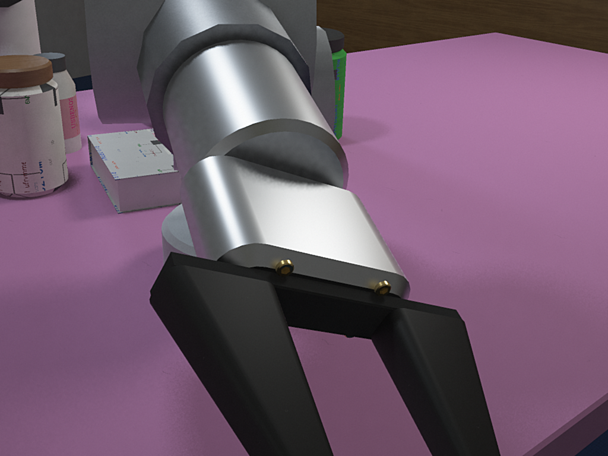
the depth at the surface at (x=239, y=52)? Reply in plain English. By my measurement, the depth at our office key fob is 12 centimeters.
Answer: The camera depth at the surface at (x=239, y=52) is 25.6 centimeters.
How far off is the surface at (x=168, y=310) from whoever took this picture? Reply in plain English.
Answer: In camera coordinates, the surface at (x=168, y=310) has a depth of 16.8 centimeters.
